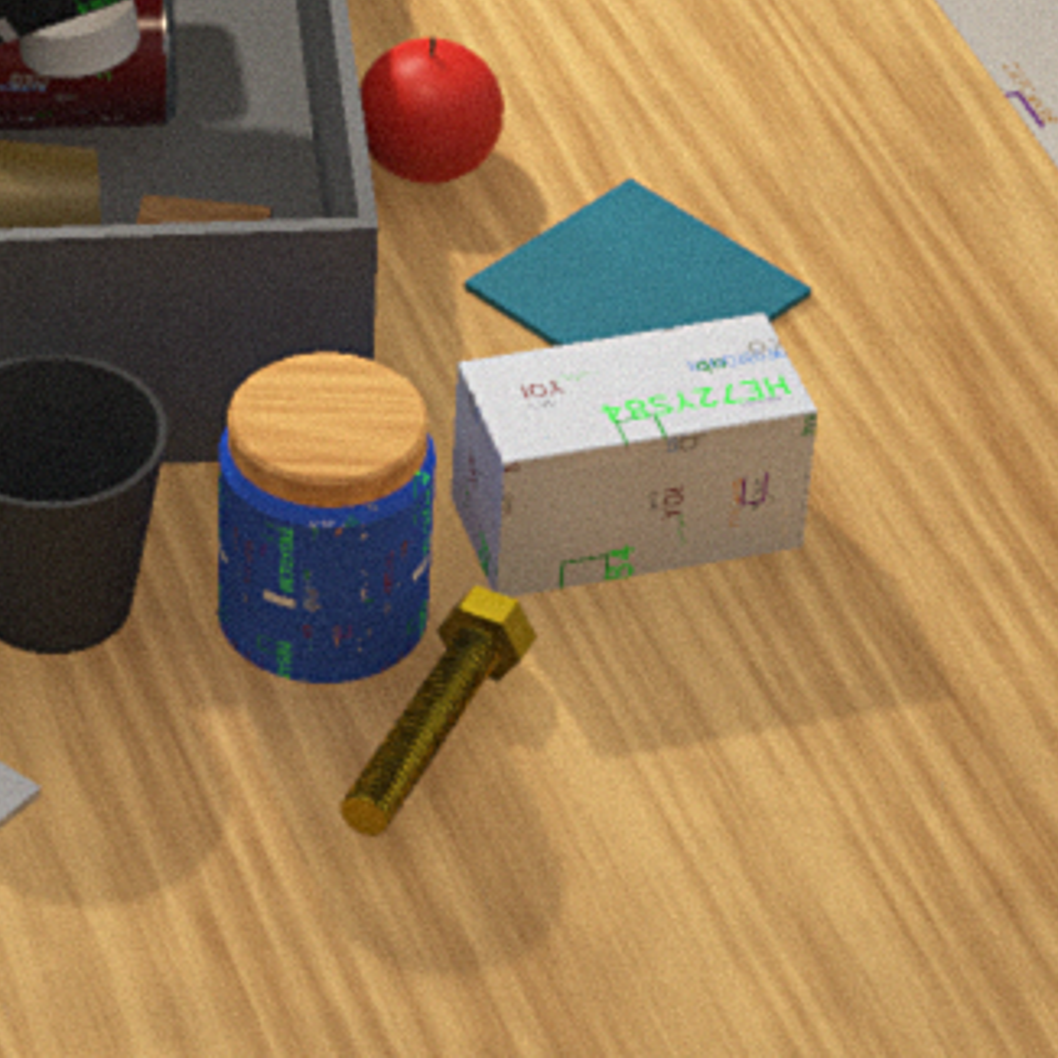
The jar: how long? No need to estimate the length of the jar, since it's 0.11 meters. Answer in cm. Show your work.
Actual size ≈ 11.0 cm (from the question)
So the length is 11.0 cm.
